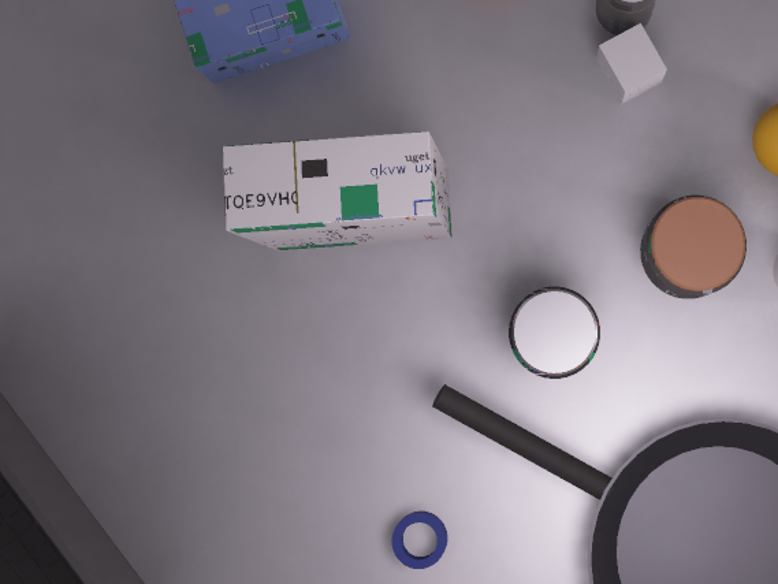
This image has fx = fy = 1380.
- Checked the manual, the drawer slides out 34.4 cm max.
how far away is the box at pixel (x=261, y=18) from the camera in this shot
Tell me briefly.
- About 122.7 cm.
